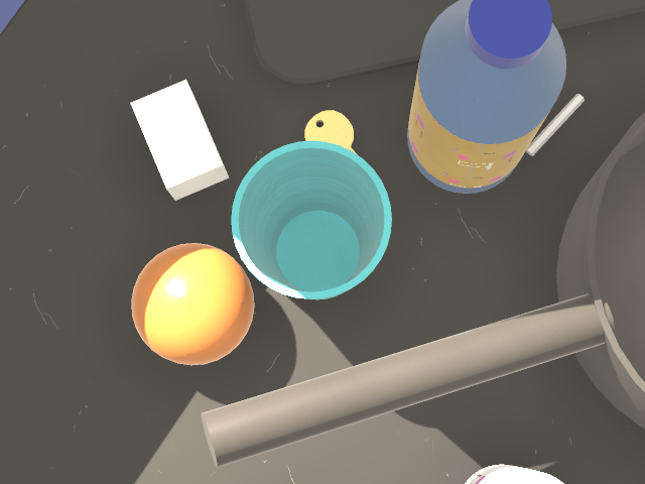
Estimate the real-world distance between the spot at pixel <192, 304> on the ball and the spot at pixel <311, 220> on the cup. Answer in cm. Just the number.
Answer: 8.7
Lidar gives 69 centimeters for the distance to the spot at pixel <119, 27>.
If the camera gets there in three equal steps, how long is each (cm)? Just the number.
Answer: 23
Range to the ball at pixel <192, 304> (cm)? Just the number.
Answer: 60.5
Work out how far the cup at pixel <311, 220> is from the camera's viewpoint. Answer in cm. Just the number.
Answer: 66.7
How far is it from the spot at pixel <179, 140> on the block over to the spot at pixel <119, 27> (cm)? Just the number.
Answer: 8.8
